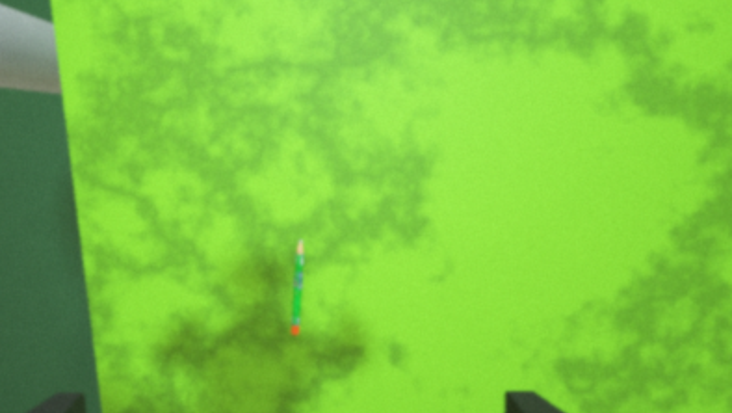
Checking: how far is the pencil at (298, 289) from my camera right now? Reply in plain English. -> The z-distance from the camera to the pencil at (298, 289) is 393 millimetres.
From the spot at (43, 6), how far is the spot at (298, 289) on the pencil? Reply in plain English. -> Between the spot at (298, 289) on the pencil and the spot at (43, 6), the distance is 1222 millimetres.
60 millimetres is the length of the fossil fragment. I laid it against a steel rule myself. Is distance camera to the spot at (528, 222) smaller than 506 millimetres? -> yes
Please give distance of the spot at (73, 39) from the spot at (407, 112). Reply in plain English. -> The straight-line distance between the spot at (73, 39) and the spot at (407, 112) is 296 millimetres.
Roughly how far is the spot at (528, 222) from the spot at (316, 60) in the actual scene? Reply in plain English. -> As the crow flies, the spot at (528, 222) to the spot at (316, 60) is 231 millimetres.
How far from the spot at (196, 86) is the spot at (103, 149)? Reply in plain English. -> Measured in 3D, the distance from the spot at (103, 149) to the spot at (196, 86) is 102 millimetres.
